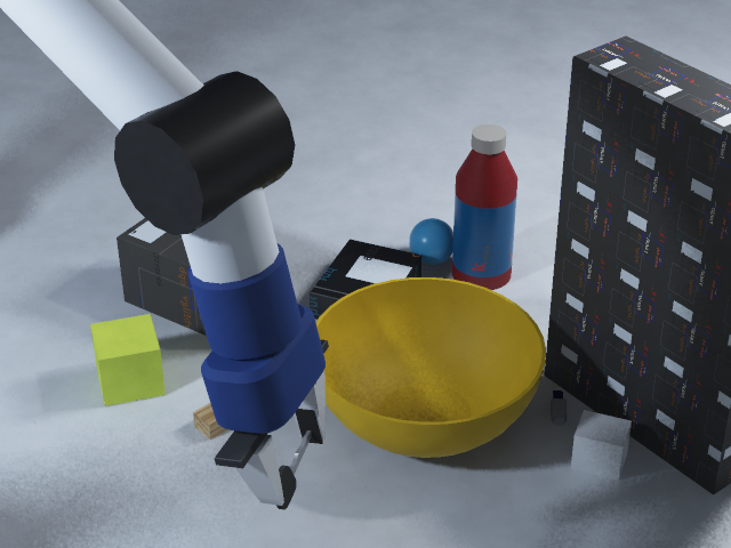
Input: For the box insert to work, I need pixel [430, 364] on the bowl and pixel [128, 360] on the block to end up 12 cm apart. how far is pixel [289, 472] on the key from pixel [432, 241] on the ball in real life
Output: Approximately 43.1 cm
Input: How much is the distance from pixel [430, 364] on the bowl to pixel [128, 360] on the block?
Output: Approximately 24.6 cm
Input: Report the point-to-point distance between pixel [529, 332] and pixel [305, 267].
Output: Approximately 26.8 cm
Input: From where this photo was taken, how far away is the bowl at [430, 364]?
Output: Approximately 116.7 cm
